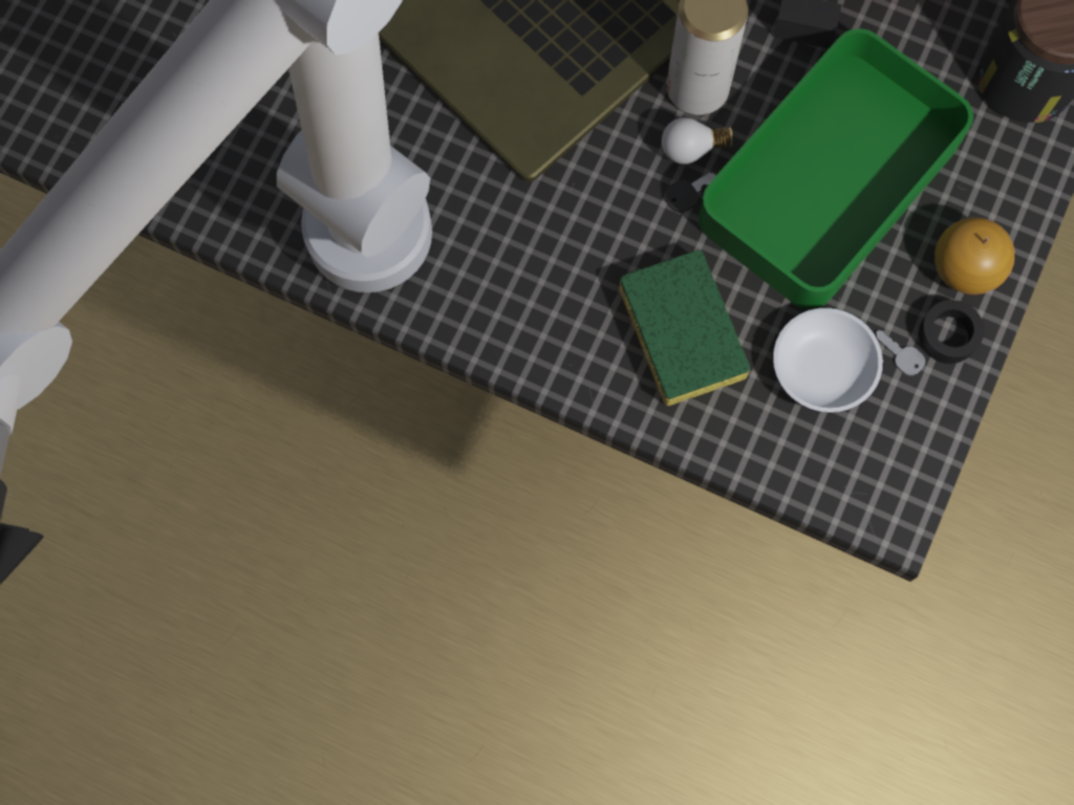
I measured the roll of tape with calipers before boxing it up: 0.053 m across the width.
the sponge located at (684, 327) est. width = 0.075 m
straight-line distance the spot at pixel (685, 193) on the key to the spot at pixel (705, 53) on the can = 0.129 m
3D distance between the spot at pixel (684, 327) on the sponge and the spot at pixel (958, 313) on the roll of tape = 0.224 m
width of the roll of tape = 0.053 m
